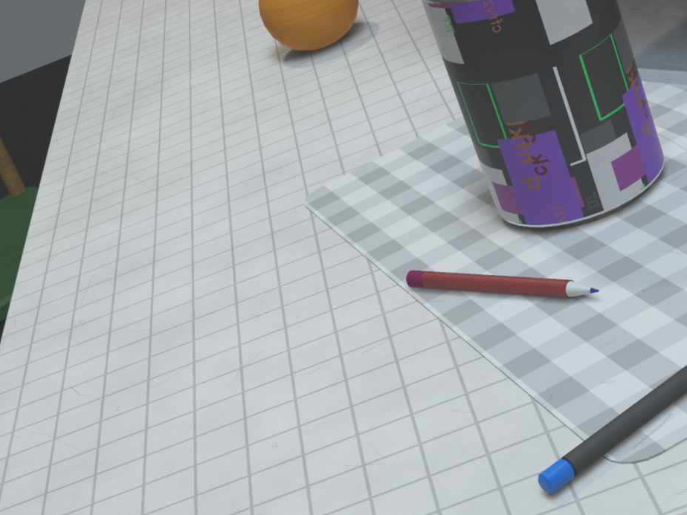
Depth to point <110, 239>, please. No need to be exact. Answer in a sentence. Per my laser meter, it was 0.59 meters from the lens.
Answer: No need to estimate: it's 0.59 meters.
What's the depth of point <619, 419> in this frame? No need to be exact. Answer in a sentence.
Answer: That's 0.35 meters.
